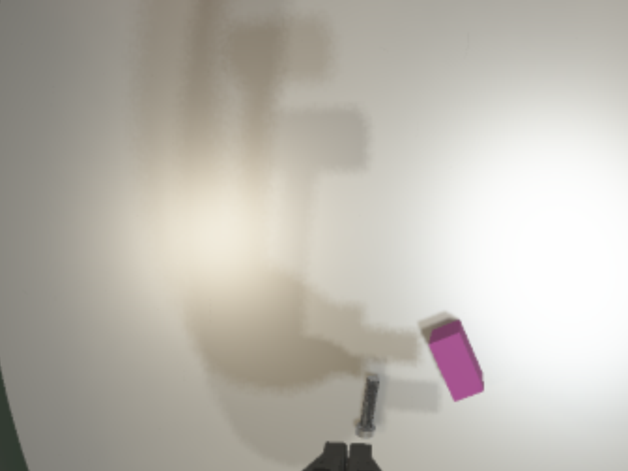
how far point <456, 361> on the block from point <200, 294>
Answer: 16.9 centimetres.
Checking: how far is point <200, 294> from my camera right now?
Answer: 30 centimetres.
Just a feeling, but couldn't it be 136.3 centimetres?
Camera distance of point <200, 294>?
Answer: 30 centimetres.
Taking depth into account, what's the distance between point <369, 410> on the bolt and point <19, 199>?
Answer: 34.1 centimetres.
